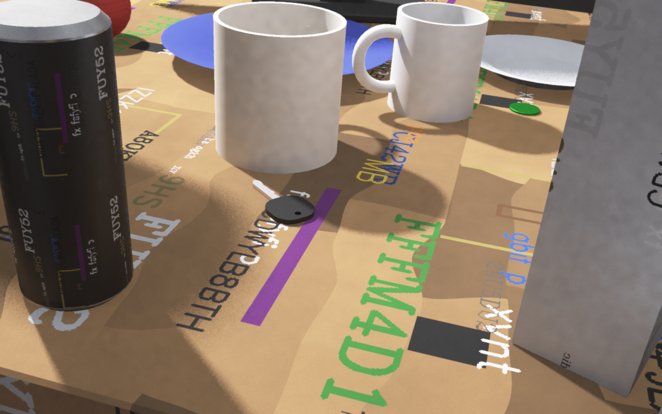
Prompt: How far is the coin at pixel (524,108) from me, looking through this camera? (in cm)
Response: around 59.7 centimeters

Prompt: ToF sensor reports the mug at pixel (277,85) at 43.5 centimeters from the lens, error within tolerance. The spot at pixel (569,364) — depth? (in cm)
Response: around 31.3 centimeters

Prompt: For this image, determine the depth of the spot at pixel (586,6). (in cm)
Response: around 101.7 centimeters

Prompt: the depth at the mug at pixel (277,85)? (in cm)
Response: 43.5 centimeters

